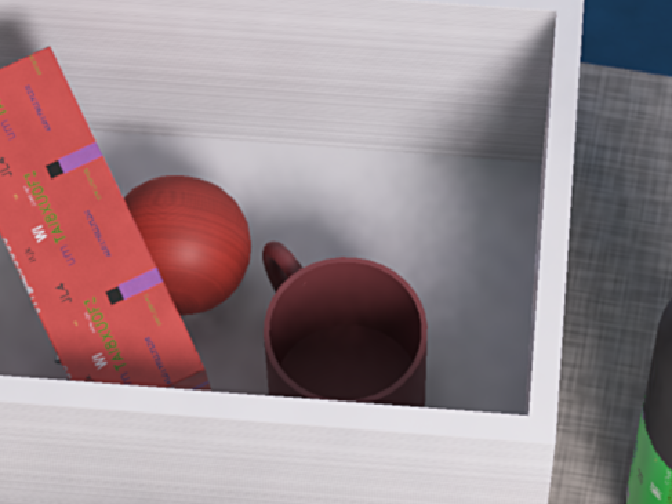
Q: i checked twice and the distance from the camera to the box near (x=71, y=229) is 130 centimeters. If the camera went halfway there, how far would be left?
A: 65 centimeters
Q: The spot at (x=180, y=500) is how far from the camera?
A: 132 centimeters
